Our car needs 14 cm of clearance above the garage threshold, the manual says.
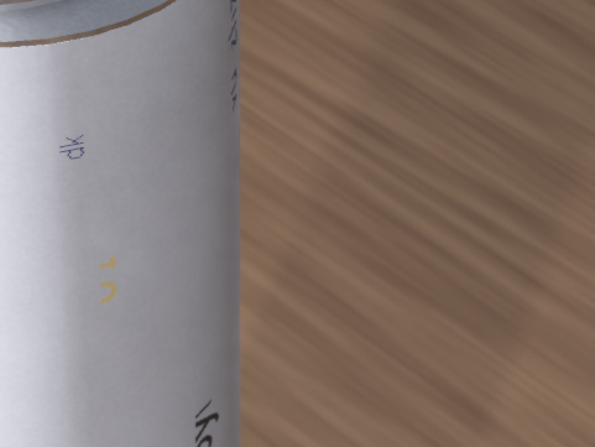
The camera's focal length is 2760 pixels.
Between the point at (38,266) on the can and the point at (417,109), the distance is 47.4 cm.
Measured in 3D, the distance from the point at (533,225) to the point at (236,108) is 41.6 cm.
